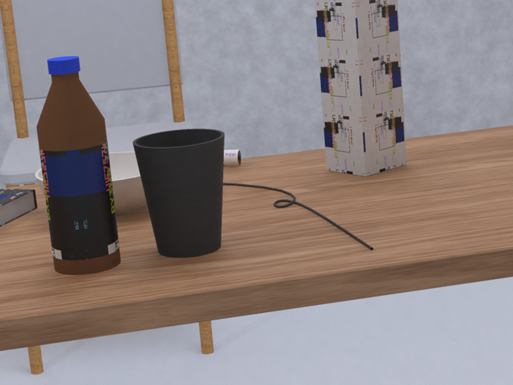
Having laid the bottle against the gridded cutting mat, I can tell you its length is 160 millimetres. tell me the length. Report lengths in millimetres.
160 millimetres
